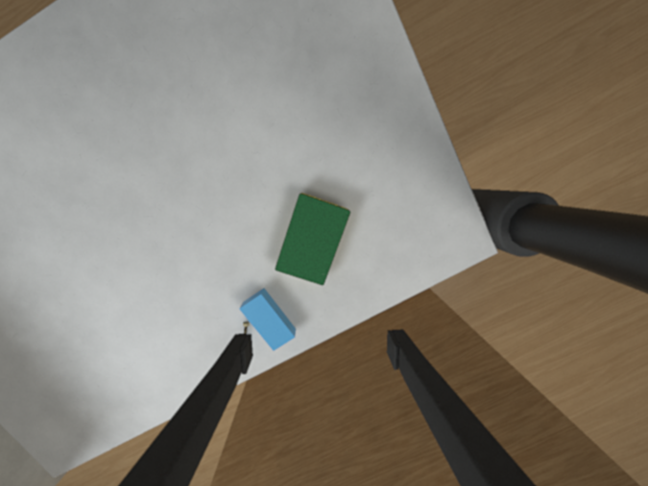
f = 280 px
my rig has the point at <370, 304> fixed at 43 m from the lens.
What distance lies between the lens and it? That 43 m doesn't fit this picture. I'd estimate 42.7 centimetres.
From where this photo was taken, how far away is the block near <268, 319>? 40 centimetres.
